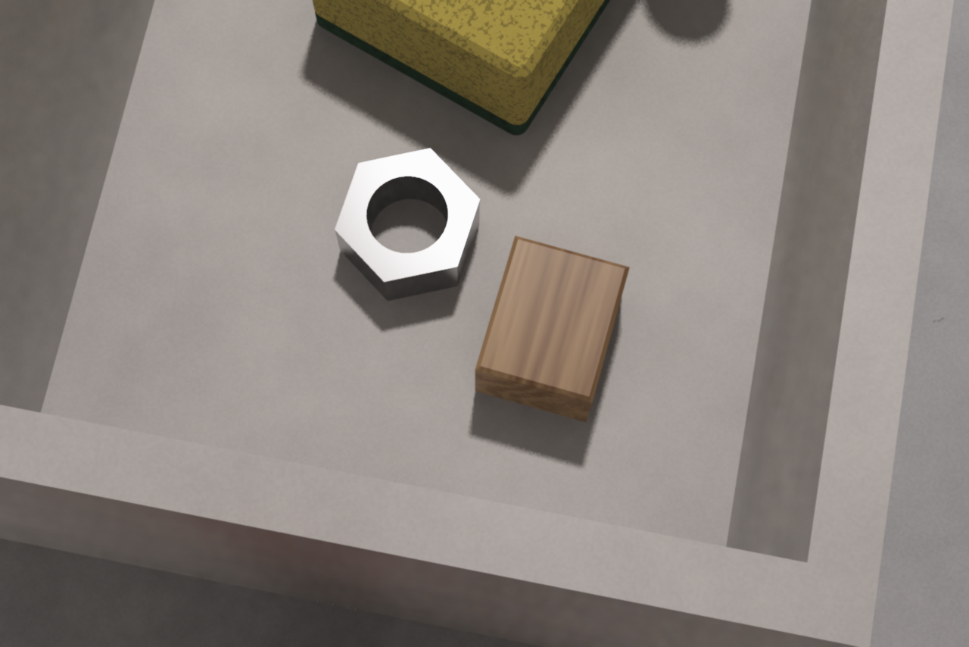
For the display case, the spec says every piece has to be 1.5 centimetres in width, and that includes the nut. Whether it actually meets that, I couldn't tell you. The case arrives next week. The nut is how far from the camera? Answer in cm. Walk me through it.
True size ~ 3.6 cm
Edge pixels: (337, 239), (478, 209)
Apparent size = sqrt((478 - 337)**2 + (239 - 209)**2) = 144 px
Focal length ~ 1640 px
Distance = focal length * true size / apparent size = 1640 * 3.6 / 144 = 41.0 cm
